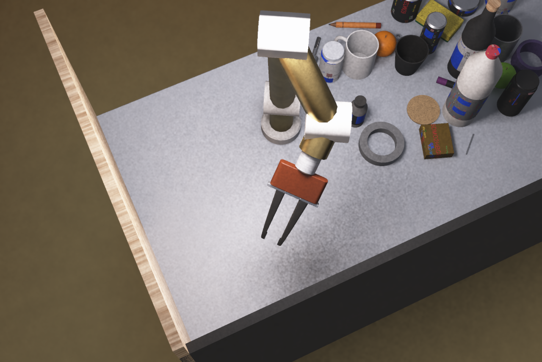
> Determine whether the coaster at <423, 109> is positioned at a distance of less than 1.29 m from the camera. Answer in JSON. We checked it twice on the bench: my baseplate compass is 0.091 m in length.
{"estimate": false}
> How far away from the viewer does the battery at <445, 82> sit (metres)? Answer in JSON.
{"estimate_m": 1.9}
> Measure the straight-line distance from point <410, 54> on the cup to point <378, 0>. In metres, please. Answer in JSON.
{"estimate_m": 0.91}
